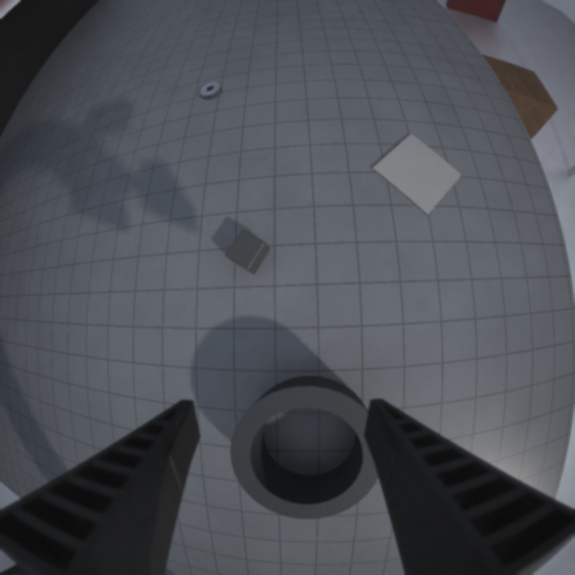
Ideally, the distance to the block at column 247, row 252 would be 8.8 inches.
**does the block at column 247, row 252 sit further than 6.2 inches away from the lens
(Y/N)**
Y

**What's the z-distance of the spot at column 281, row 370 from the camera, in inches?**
about 8.7 inches

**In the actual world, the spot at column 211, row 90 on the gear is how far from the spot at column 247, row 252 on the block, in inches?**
about 9 inches

